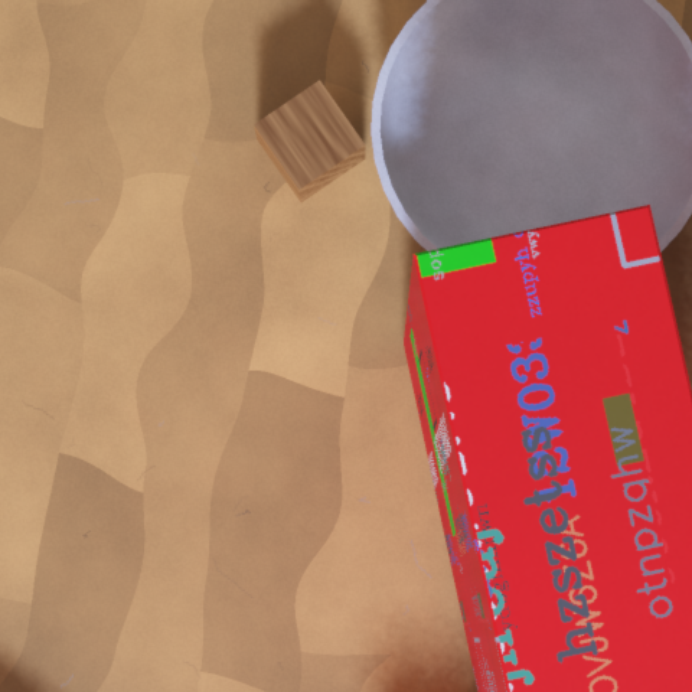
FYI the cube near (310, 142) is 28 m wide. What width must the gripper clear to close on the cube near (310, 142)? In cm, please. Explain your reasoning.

28 m can't be right, so I'll go by the picture.
Depth ~ 90.3 cm
Edge pixels: (276, 165), (345, 117)
Size in pixels = sqrt((345 - 276)**2 + (165 - 117)**2) = 84 px
Focal length ~ 2690 px
Physical size = depth * size in pixels / focal length = 90.3 * 84 / 2690 = 2.8 cm
